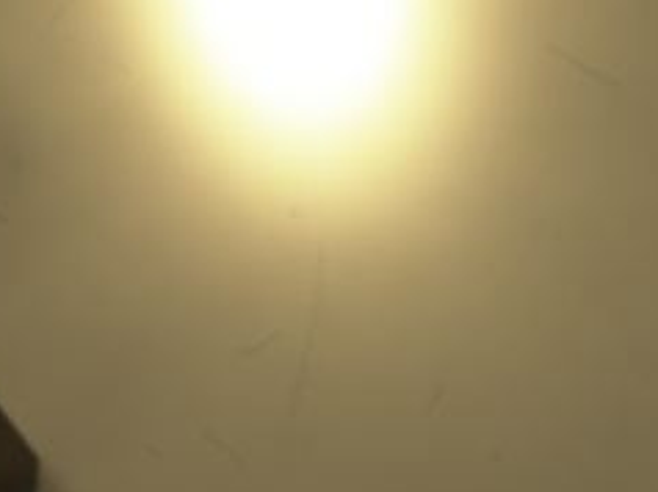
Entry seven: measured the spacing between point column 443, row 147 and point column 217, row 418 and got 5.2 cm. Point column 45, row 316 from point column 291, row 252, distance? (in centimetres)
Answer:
3.6
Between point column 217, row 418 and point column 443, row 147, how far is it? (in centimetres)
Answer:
5.2
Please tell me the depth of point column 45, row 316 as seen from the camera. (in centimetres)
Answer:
18.1
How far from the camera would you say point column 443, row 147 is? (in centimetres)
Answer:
18.7
